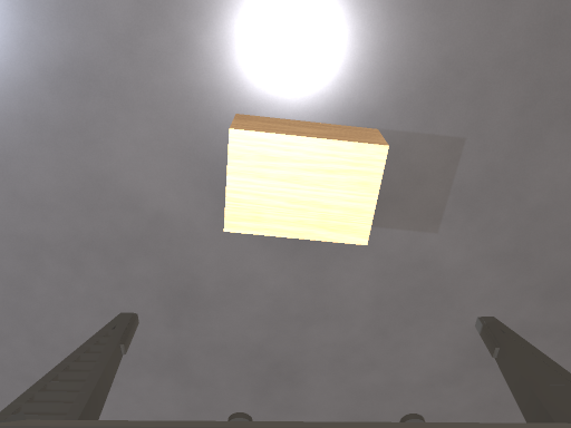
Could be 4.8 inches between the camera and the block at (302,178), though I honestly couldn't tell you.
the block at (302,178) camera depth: 9.1 inches
